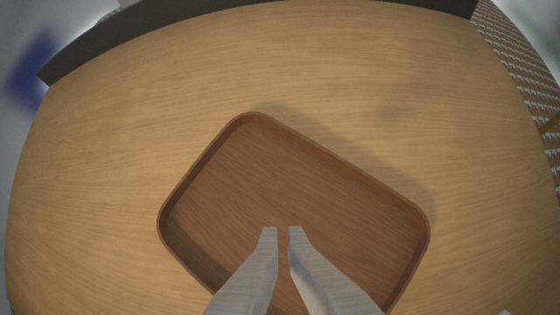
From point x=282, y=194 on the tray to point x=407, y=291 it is 7.6 in.
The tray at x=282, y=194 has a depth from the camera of 9.7 in.
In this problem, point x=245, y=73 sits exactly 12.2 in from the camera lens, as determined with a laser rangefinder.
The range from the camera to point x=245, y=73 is 12.2 in.
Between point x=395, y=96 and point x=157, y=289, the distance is 15.8 in.
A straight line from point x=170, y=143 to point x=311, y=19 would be 13.2 in long.
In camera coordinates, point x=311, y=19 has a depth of 13.9 in.
